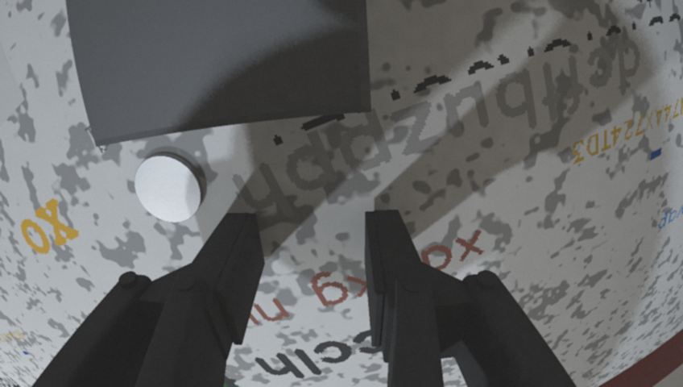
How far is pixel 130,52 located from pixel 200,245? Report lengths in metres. ~0.075 metres.
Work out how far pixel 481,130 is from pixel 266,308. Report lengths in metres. ~0.091 metres.
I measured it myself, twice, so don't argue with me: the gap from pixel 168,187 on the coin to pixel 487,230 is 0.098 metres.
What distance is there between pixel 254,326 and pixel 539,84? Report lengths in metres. ~0.125 metres.
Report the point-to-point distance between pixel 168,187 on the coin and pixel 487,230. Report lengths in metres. 0.098 metres.
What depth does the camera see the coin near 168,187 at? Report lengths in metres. ~0.087 metres.
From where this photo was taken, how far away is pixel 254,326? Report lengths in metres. ~0.118 metres.
